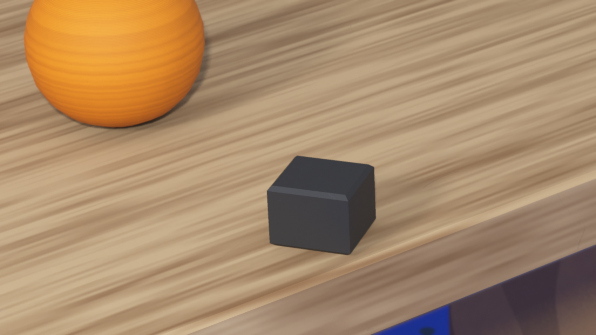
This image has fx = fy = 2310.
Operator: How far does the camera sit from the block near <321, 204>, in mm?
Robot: 747
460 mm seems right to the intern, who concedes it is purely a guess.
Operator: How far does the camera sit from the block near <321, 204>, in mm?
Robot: 747
